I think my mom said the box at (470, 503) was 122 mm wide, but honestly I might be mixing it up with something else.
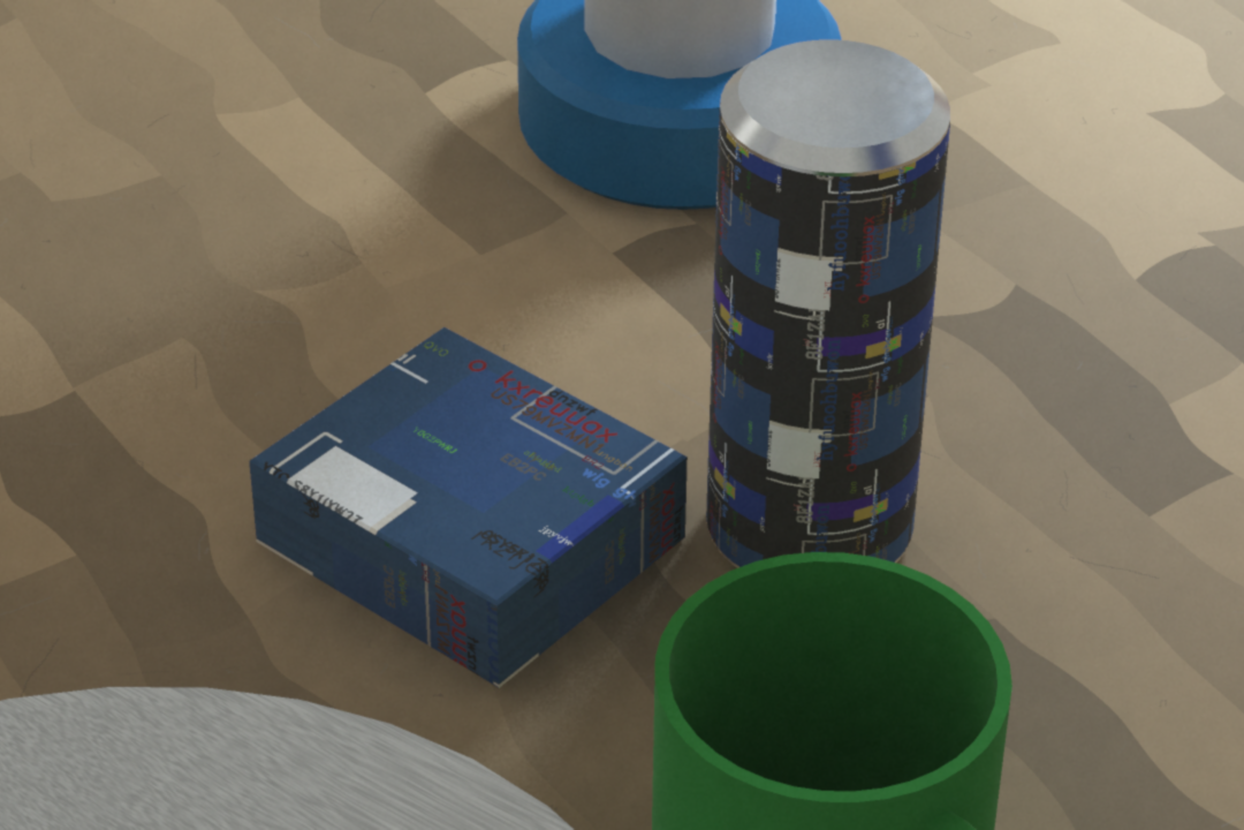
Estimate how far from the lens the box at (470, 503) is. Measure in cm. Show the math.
Actual size ≈ 8.8 cm
Opposite edges: (323, 410), (620, 588)
Size in the image = sqrt((620 - 323)^2 + (588 - 410)^2) = 346 px
Focal length ≈ 3020 px
Distance = focal length * actual size / size in the image = 3020 * 8.8 / 346 = 76.8 cm
